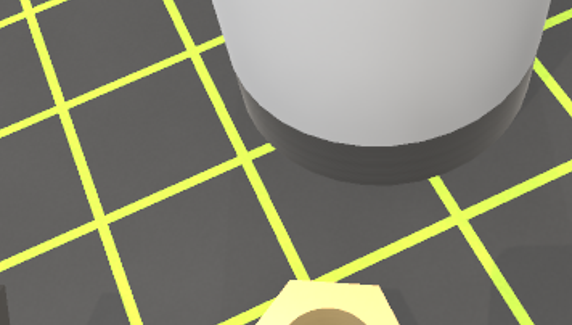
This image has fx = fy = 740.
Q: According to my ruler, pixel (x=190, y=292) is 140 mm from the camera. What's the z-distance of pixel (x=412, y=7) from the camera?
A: 102 mm
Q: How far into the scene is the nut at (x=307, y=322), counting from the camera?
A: 125 mm
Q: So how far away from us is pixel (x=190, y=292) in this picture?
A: 140 mm
